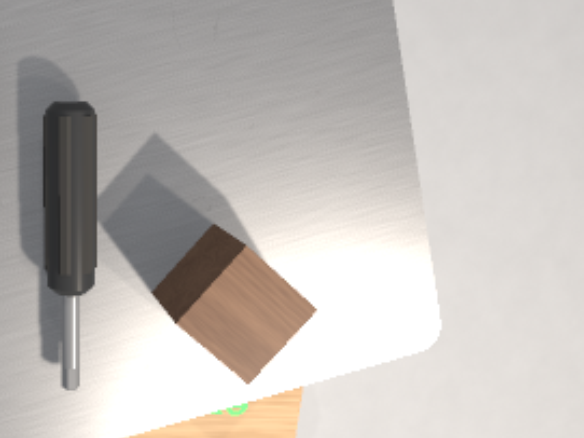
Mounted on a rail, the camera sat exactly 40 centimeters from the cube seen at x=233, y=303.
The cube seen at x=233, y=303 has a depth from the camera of 40 centimeters.
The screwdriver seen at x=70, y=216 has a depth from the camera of 38.3 centimeters.
